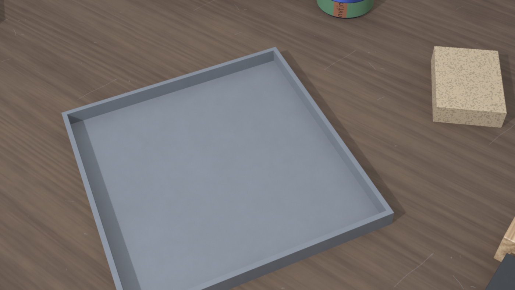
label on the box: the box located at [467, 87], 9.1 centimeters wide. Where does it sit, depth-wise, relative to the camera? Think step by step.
Physical size ≈ 9.1 cm, as given
Endpoints: (432, 84), (503, 89)
Size in the image = √((503 - 432)² + (89 - 84)²) = 71 px
Focal length ≈ 620 px
Distance = focal length × physical size / size in the image = 620 × 9.1 / 71 = 79.5 cm
